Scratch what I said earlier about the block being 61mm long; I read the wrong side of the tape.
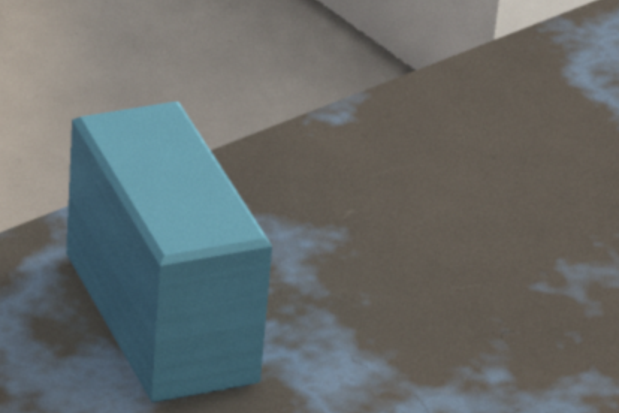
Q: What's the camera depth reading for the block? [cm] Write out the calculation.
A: Physical size ≈ 5.9 cm
Opposite edges: (91, 115), (246, 385)
Size in the image = √((246 − 91)² + (385 − 115)²) = 311 px
Focal length ≈ 3590 px
Distance = focal length × physical size ÷ size in the image = 3590 × 5.9 ÷ 311 = 68.1 cm
